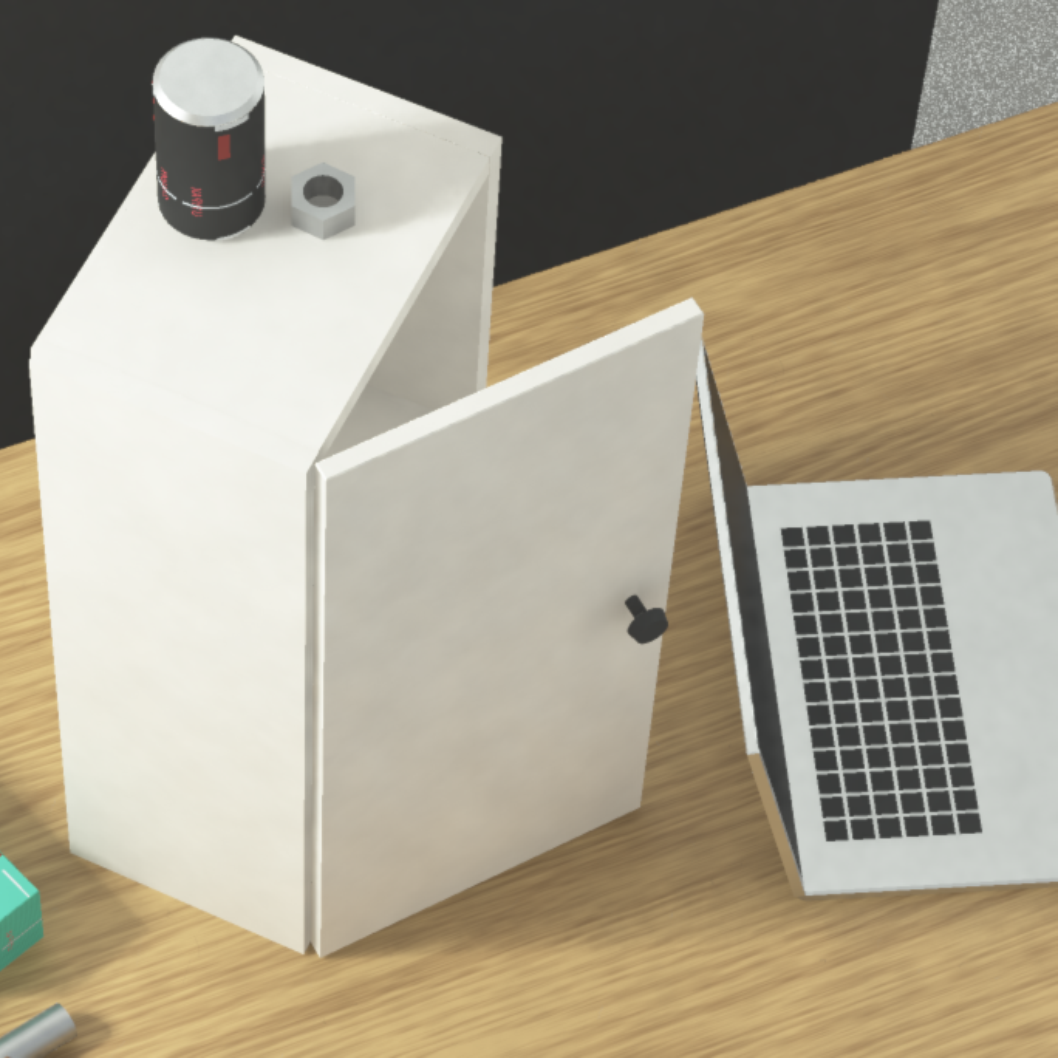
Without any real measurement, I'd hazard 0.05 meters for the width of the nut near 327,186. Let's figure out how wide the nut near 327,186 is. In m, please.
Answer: Approx. 0.04 meters
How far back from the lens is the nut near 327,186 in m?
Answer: Approx. 2.78 meters
